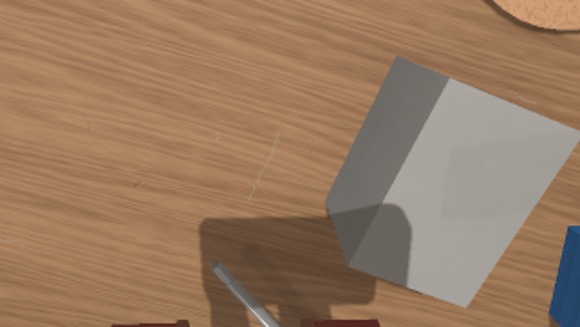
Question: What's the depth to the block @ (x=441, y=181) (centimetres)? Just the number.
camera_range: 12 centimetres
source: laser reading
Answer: 12

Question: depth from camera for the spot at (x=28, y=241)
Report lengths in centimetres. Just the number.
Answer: 16.4

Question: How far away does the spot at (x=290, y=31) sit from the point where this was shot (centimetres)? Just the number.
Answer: 14.6

